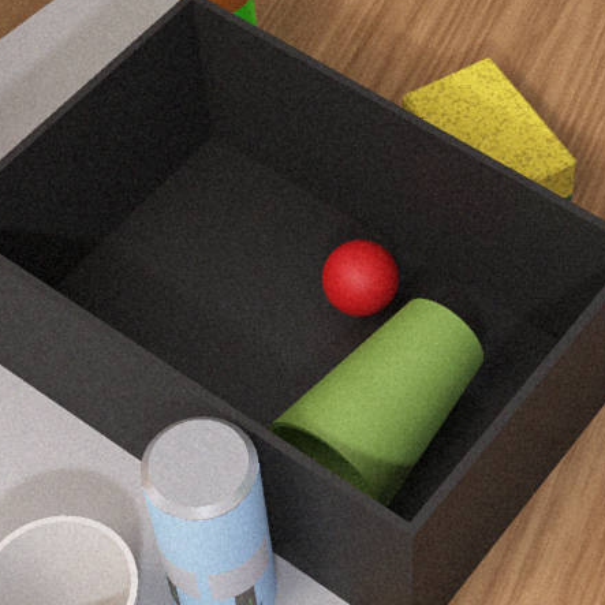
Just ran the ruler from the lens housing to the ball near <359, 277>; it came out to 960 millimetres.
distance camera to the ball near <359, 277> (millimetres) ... 960
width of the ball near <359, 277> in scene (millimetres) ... 41
